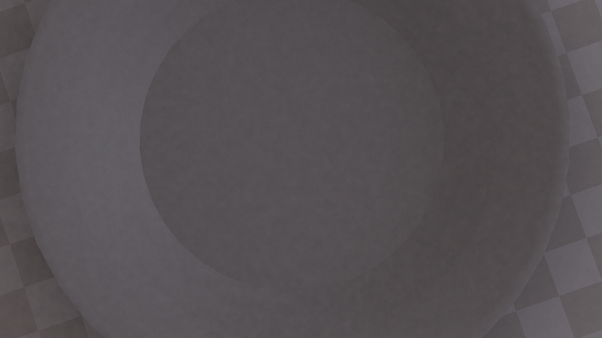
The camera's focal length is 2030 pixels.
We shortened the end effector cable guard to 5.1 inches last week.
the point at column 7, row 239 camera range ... 25.3 inches
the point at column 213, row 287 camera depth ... 25 inches
